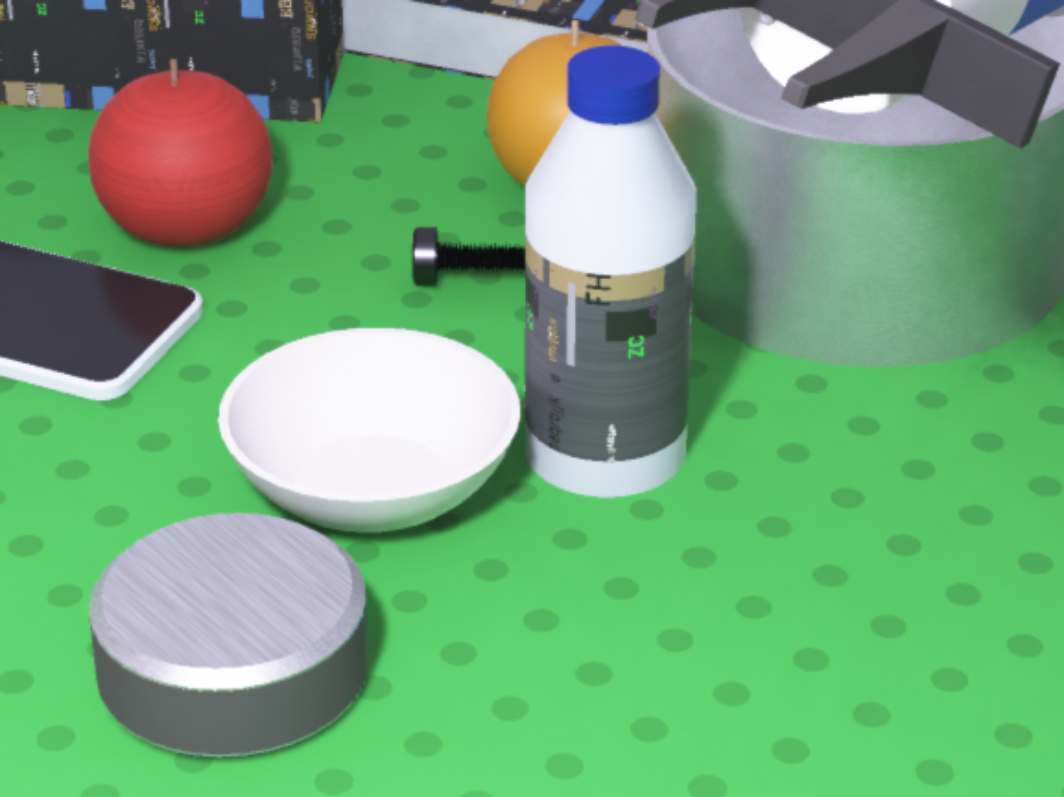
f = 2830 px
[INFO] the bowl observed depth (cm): 99.5
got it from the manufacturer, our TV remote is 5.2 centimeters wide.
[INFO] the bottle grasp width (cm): 5.5
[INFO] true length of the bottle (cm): 15.7
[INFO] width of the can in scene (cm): 8.3
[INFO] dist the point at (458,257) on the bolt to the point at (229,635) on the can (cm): 26
